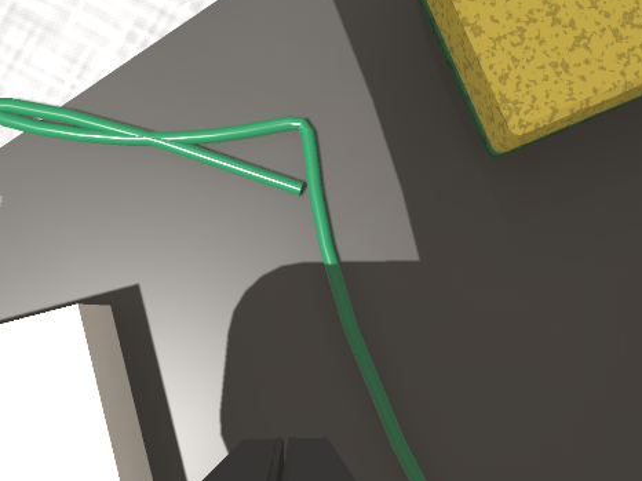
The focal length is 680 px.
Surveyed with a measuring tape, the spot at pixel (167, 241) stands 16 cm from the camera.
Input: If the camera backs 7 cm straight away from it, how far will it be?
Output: 23 cm
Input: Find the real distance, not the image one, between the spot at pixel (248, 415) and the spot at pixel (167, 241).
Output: 4.4 cm
